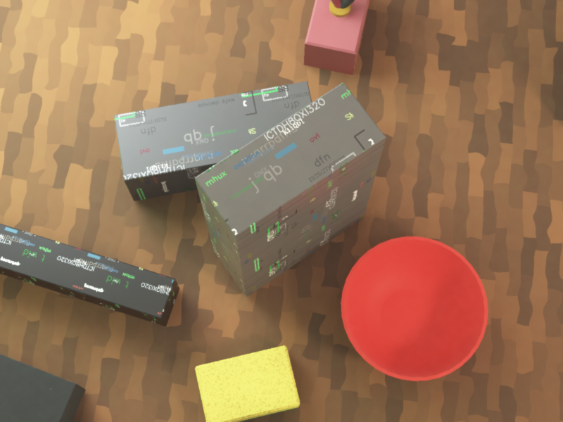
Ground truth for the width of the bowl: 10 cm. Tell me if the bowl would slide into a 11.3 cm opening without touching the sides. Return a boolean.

true

